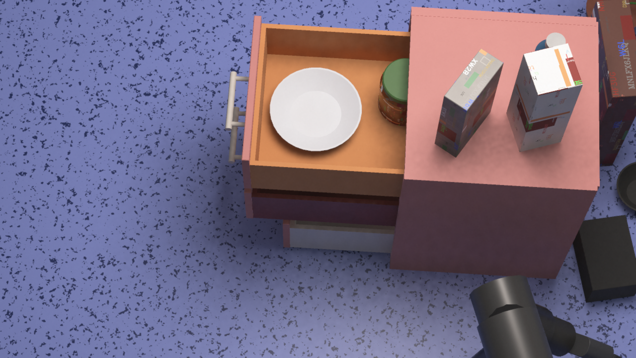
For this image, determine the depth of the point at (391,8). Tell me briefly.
Around 302 centimetres.
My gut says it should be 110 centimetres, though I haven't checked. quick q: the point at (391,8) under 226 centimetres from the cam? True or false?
False.
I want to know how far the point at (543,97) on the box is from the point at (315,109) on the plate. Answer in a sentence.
It comes to 49 centimetres.
